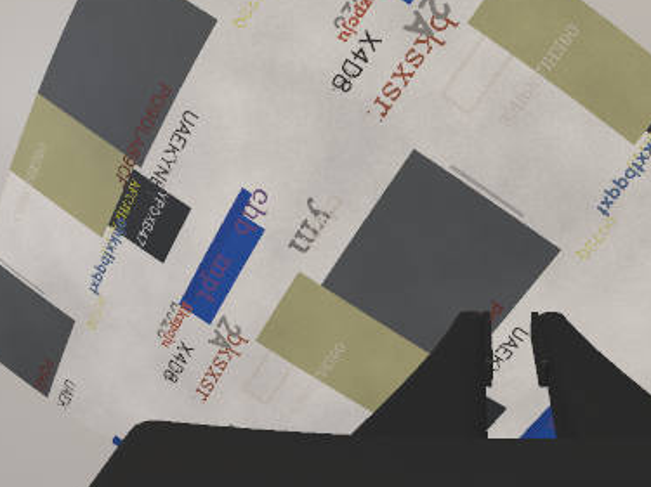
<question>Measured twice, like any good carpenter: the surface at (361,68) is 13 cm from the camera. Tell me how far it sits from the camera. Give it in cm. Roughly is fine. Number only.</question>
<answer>13</answer>
